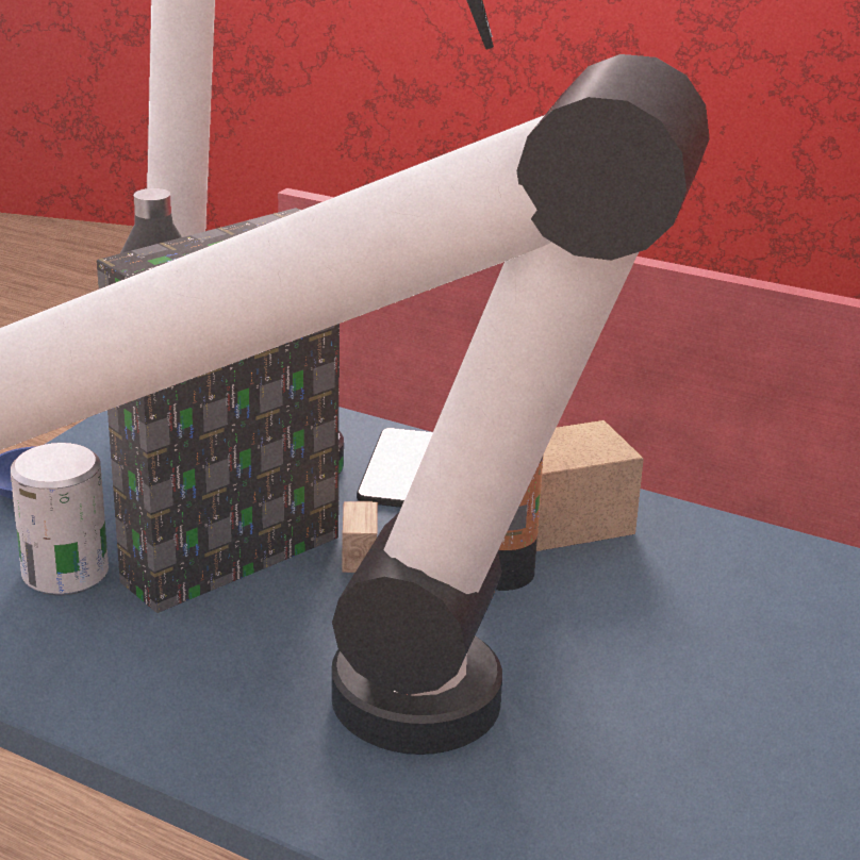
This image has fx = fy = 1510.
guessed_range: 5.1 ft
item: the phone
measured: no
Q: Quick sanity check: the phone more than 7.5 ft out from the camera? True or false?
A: false
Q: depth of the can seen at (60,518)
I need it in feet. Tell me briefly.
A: Roughly 4 ft.
